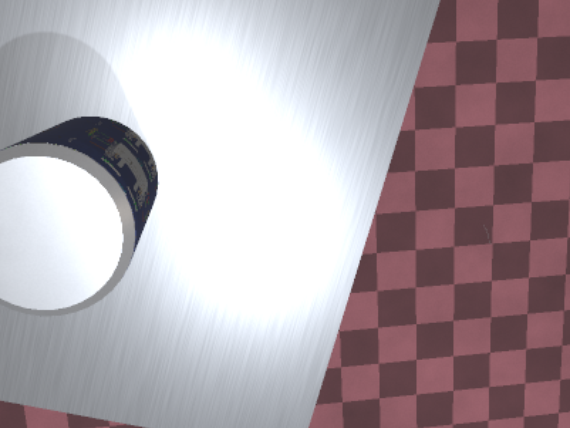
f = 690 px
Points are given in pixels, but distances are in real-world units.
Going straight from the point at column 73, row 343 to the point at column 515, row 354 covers 0.264 m.
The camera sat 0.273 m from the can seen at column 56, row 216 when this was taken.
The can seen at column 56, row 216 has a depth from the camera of 0.273 m.
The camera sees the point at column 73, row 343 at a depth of 0.424 m.
